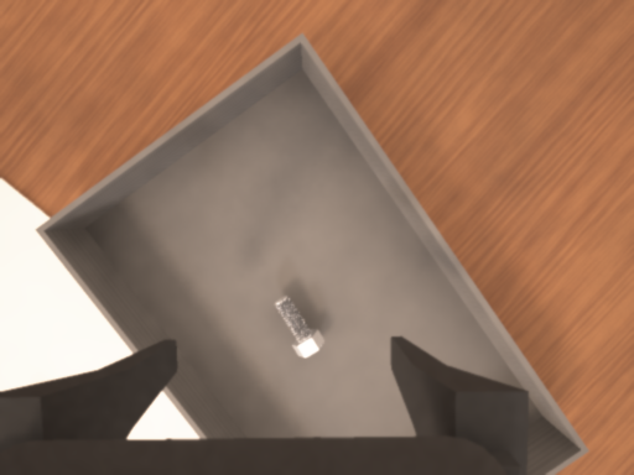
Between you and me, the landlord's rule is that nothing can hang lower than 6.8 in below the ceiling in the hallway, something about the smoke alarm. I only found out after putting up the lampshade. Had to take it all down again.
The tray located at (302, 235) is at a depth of 7.9 in.
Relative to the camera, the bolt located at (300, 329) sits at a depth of 7.6 in.
